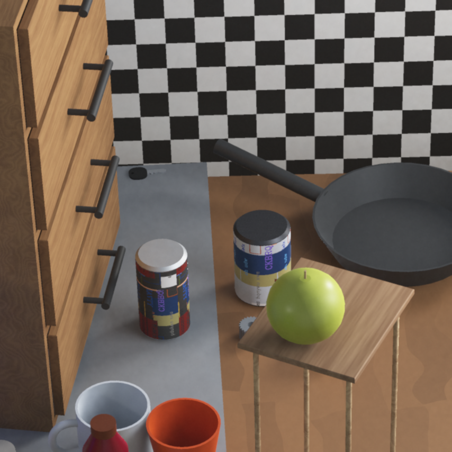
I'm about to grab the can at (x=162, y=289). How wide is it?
0.07 metres
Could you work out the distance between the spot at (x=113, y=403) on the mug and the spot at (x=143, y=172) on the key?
0.53 metres
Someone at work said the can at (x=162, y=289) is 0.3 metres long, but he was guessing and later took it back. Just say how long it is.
0.13 metres
